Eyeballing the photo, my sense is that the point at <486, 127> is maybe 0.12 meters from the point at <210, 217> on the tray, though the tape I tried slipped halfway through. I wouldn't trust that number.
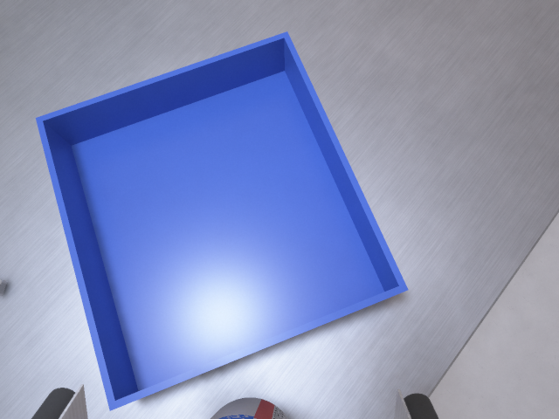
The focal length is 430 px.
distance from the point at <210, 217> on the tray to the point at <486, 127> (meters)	0.24
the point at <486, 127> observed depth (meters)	0.36
